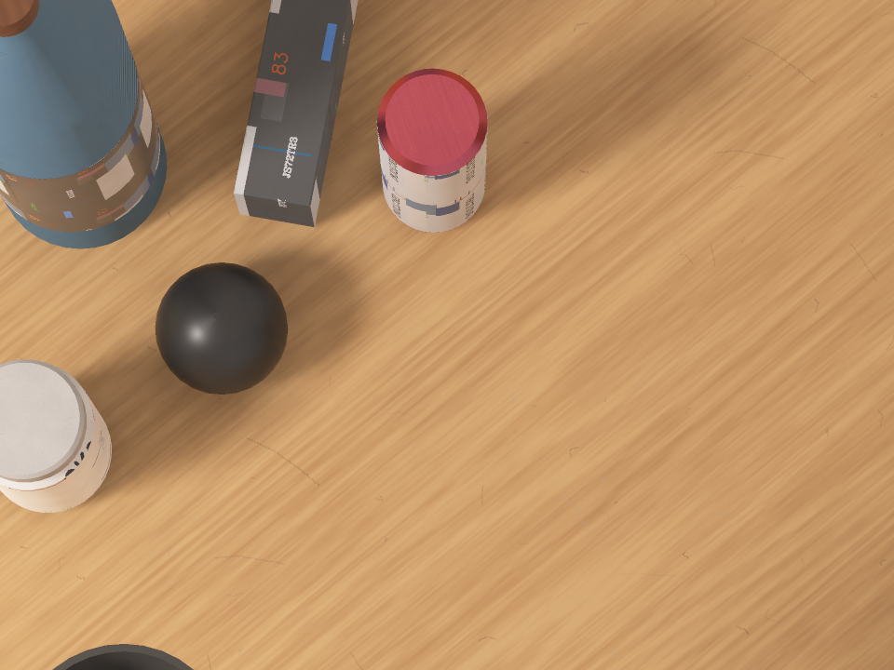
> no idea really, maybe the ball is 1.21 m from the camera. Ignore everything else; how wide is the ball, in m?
Approx. 0.06 m
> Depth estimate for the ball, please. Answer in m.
Approx. 1.6 m
